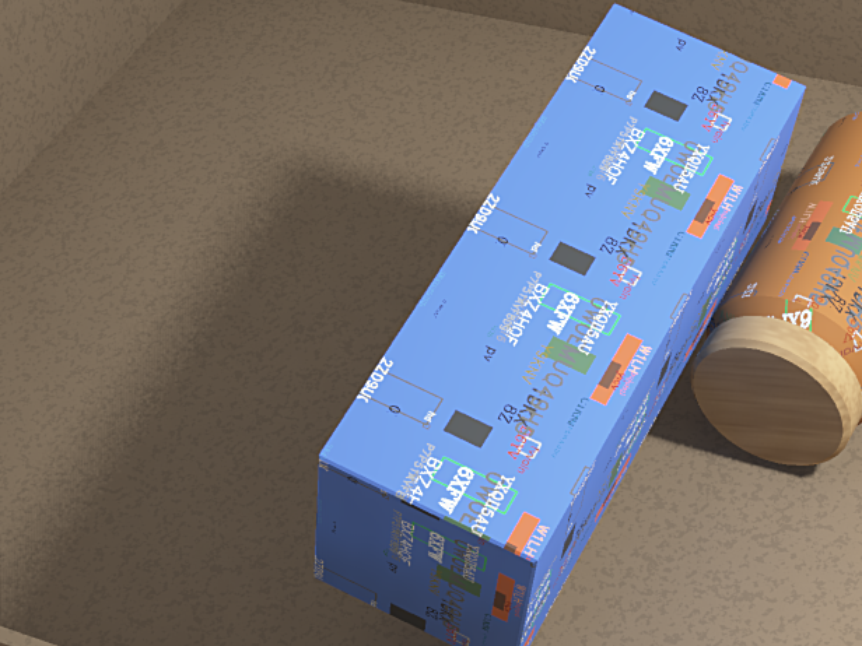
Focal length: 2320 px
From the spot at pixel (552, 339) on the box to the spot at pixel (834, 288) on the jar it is 12.1 centimetres.
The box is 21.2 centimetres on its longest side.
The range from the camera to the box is 68.6 centimetres.
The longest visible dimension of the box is 21.2 centimetres.
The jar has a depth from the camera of 76.6 centimetres.
